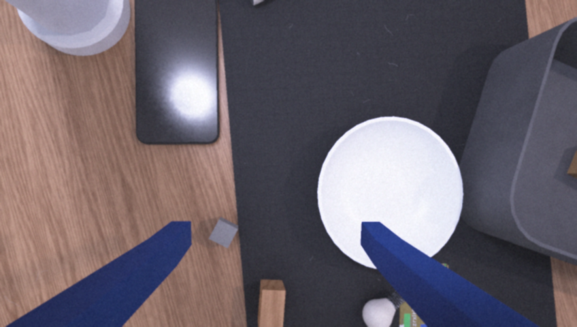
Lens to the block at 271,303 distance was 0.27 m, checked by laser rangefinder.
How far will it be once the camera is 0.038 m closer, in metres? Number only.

0.232

